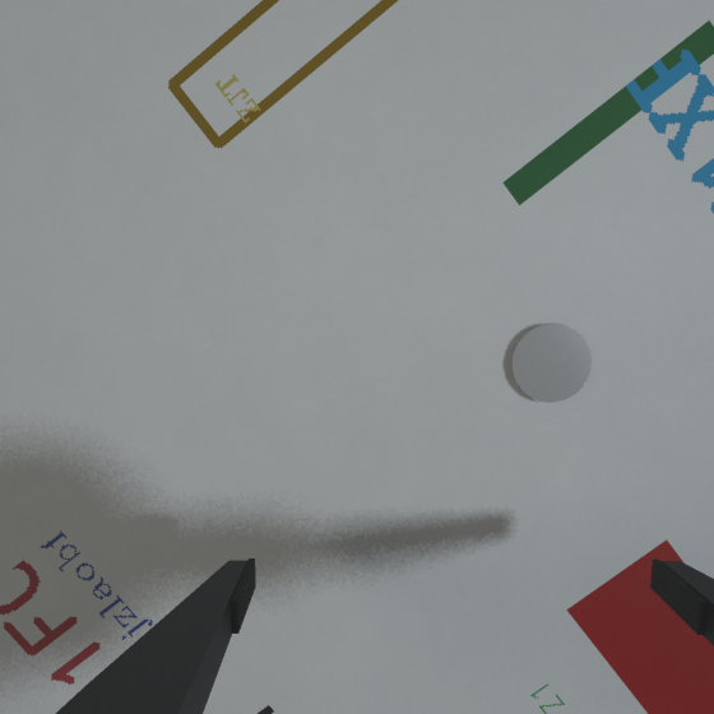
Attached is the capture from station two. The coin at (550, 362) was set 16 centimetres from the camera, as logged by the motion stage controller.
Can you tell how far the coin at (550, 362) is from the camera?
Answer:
16 centimetres
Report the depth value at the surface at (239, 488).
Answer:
16.8 centimetres
